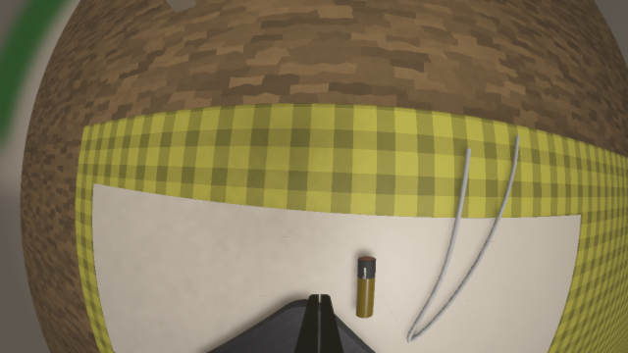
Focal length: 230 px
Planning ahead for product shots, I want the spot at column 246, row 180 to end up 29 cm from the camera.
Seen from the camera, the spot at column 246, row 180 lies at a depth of 19 cm.
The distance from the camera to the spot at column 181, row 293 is 19 cm.
